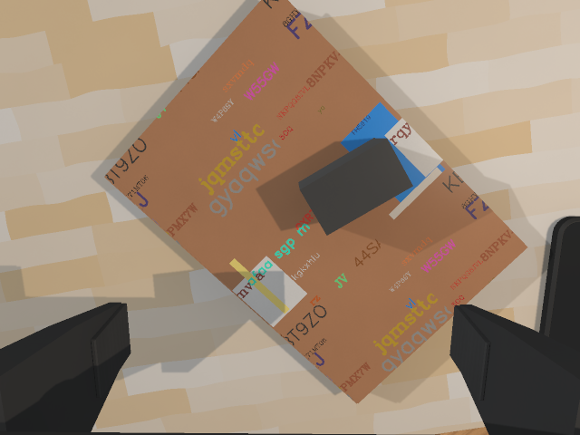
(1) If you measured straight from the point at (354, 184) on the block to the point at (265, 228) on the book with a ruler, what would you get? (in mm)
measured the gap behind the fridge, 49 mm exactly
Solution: 58
